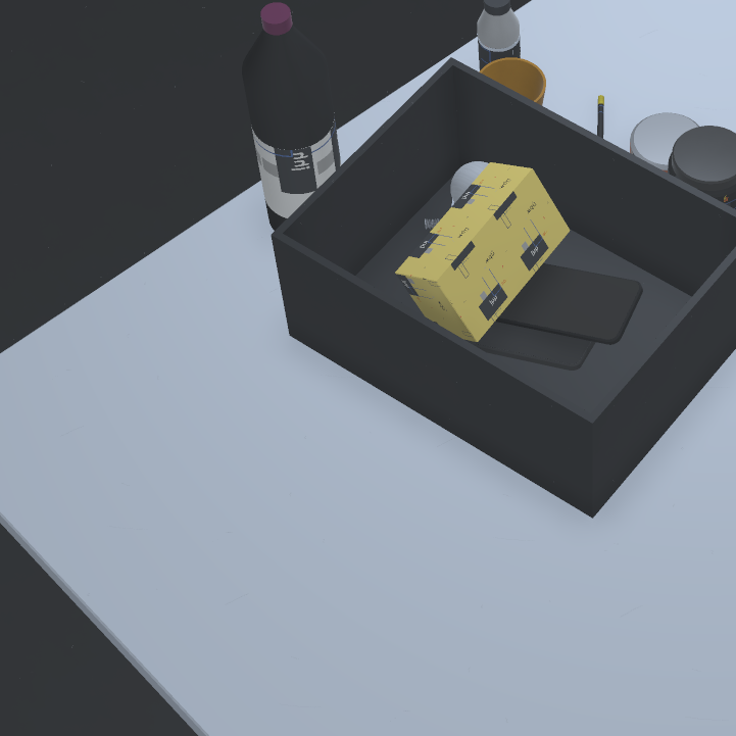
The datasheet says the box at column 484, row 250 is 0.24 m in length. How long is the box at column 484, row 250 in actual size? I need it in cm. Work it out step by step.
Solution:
Real size = 24.0 cm (given)
Answer: 24.0 cm
